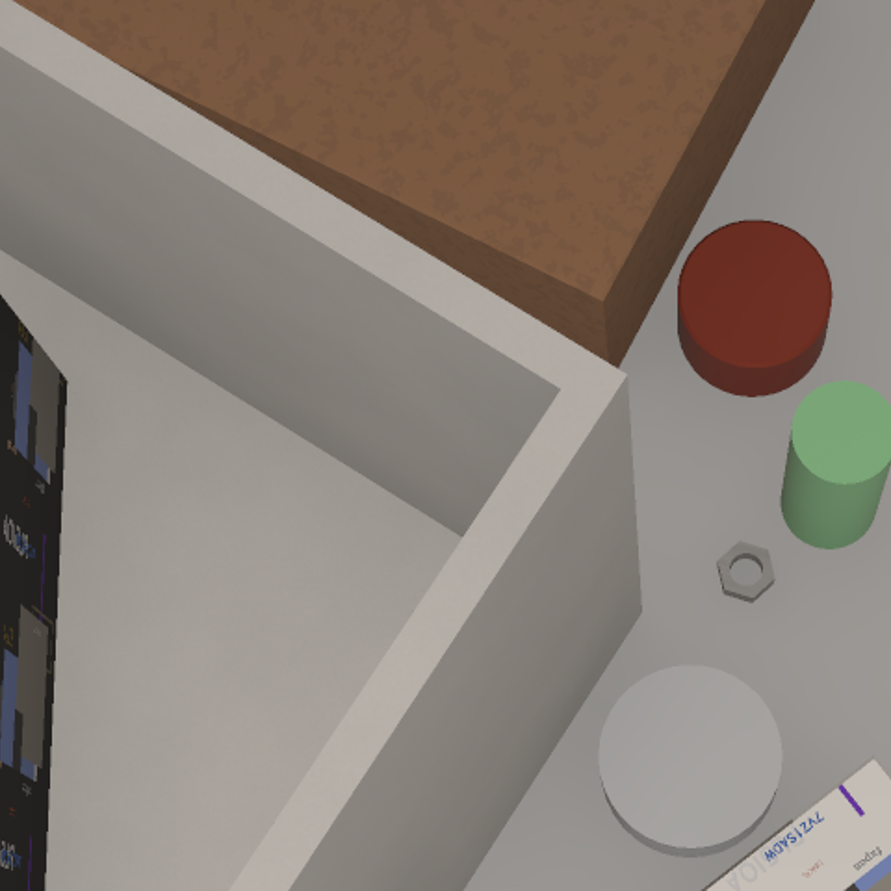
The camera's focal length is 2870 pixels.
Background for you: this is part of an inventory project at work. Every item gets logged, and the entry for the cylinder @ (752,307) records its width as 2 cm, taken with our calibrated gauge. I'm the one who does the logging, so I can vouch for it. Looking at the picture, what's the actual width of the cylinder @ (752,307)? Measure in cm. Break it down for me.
Physical size ~ 2.0 cm (your figure)
So the width is 2.0 cm.
